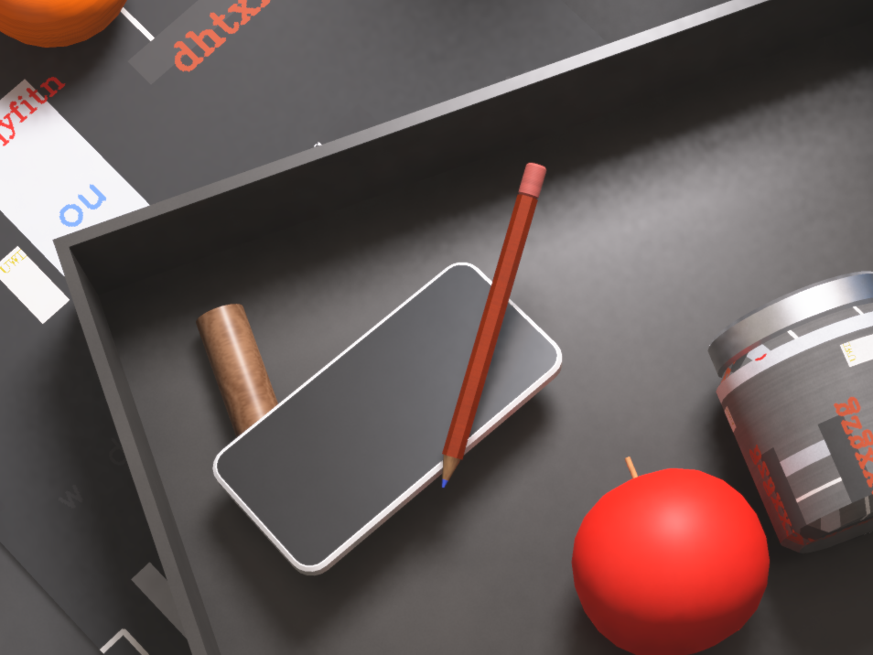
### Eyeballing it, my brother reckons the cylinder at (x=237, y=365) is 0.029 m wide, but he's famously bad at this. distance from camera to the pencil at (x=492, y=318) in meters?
0.889 m

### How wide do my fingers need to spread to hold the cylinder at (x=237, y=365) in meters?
0.022 m

